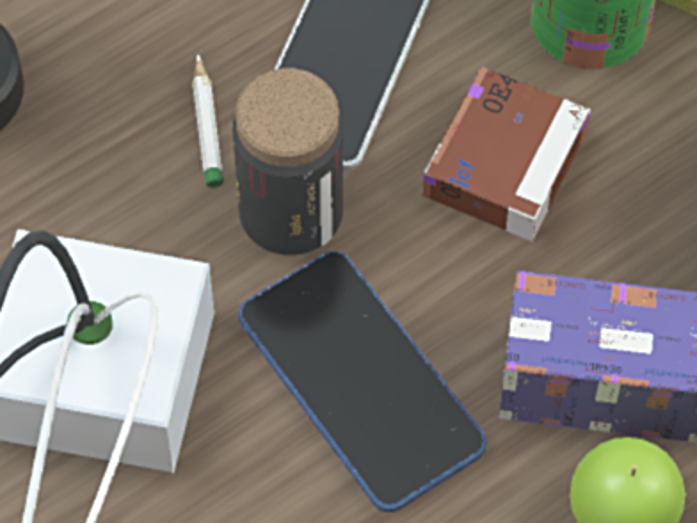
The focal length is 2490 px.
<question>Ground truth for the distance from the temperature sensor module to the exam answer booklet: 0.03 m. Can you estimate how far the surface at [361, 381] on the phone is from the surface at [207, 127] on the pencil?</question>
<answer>0.19 m.</answer>
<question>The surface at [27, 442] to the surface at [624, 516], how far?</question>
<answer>0.34 m.</answer>
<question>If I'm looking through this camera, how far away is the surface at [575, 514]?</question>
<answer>1.36 m.</answer>
